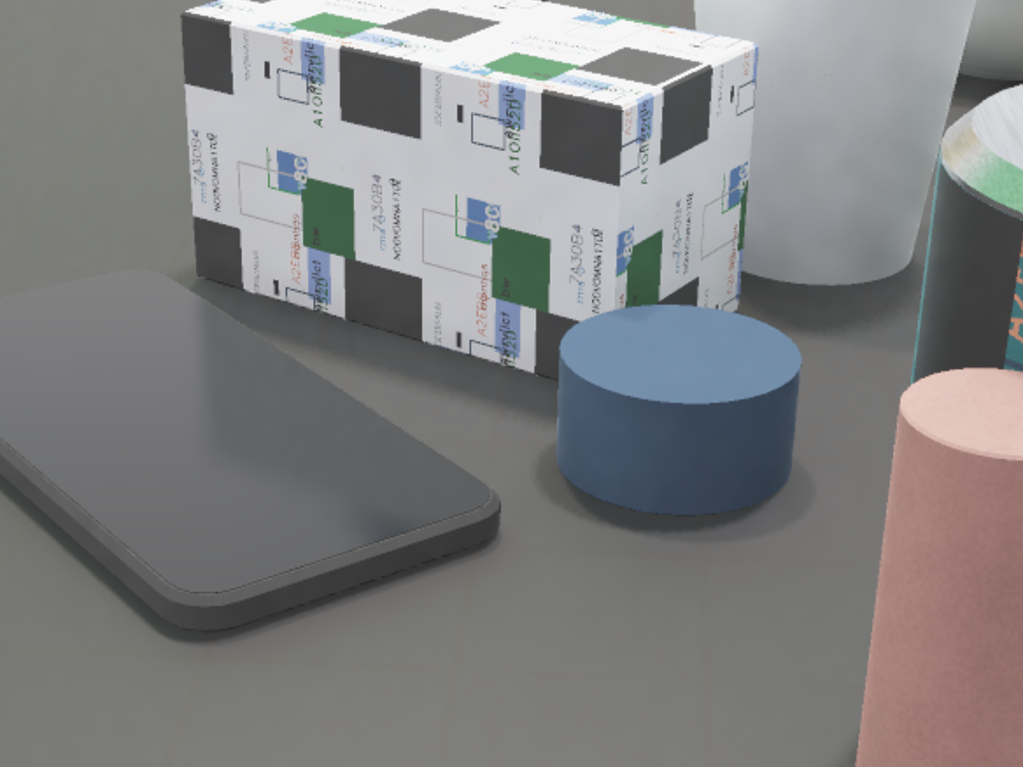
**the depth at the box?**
About 46.8 centimeters

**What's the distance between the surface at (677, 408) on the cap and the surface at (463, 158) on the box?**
About 9.4 centimeters

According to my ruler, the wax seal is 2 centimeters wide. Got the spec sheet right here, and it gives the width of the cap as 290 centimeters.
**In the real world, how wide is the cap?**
I think there's been a mix-up: it looks like 4.9 centimeters, not 290 centimeters.

